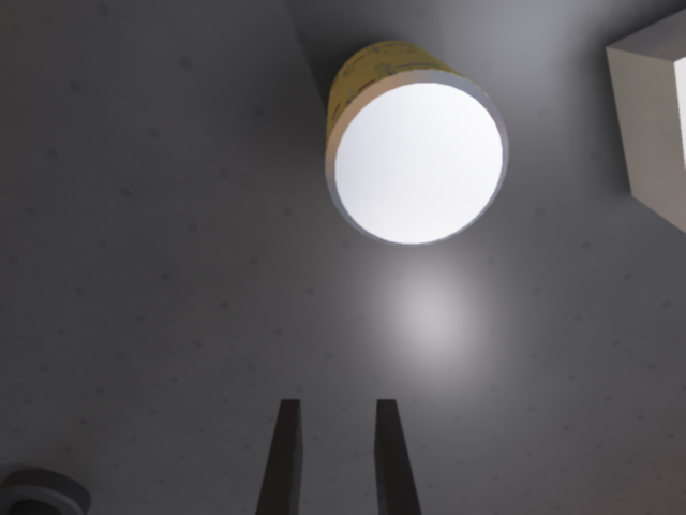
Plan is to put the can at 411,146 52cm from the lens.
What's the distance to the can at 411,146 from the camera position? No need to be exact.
17cm.
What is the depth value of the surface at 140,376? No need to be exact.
It's about 39cm away.
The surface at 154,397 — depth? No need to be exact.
Roughly 40cm from the viewpoint.
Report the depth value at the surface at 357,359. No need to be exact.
Looks like 38cm.
